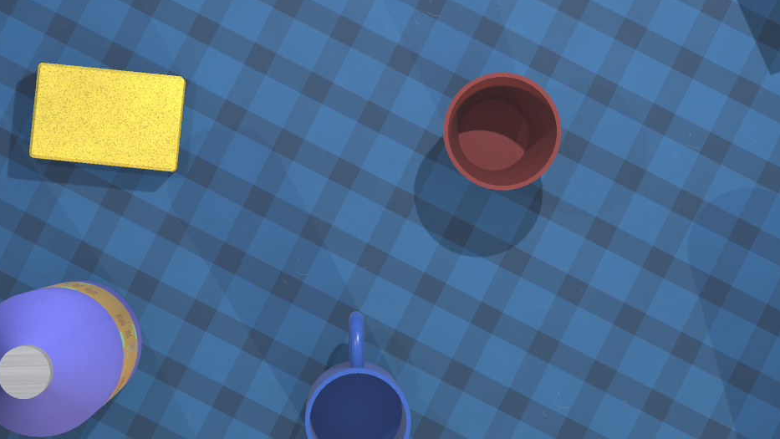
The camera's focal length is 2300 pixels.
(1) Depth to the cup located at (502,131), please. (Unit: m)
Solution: 1.62
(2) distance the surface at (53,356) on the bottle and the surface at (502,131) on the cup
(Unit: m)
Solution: 0.42
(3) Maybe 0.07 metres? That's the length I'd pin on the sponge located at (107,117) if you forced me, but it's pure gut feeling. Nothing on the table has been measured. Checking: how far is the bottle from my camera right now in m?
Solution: 1.34
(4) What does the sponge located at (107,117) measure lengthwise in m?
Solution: 0.1
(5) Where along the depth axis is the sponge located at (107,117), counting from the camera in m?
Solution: 1.6
